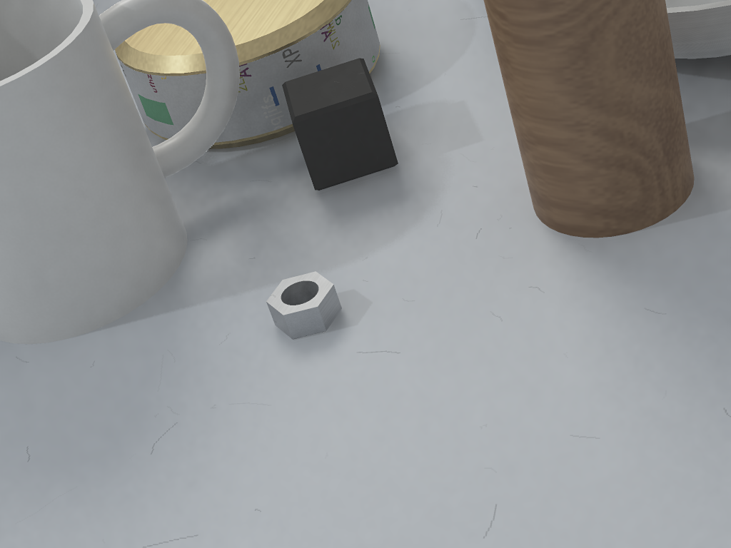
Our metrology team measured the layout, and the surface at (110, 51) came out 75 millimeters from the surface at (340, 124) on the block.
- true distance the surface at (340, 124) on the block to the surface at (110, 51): 75 millimeters
